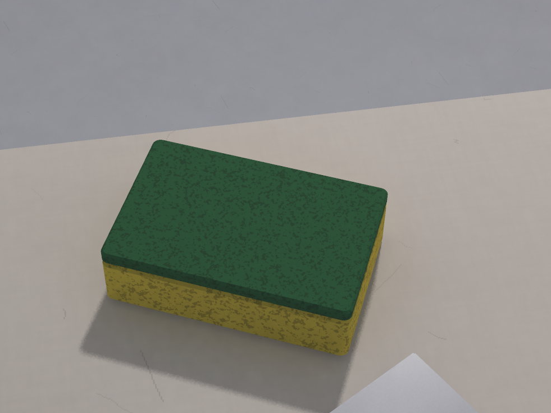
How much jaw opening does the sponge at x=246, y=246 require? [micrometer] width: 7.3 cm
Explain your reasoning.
Real size ≈ 7.3 cm (your figure)
So the width is 7.3 cm.
